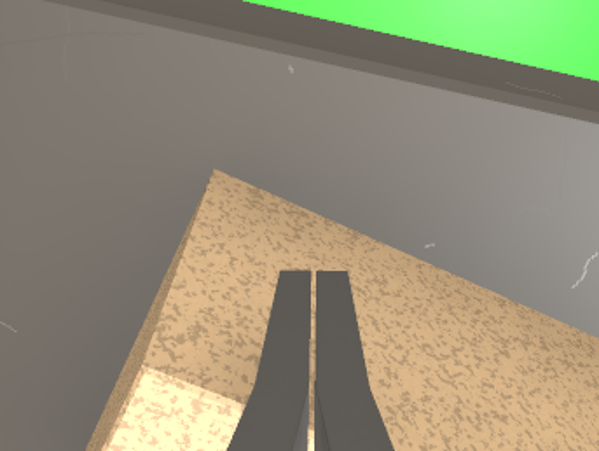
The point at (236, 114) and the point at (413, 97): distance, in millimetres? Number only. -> 39
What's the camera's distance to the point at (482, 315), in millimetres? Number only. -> 165
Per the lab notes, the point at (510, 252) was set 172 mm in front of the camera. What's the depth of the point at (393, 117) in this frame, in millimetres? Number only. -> 156
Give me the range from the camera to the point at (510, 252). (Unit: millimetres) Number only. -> 172
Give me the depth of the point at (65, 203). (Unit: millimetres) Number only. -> 172
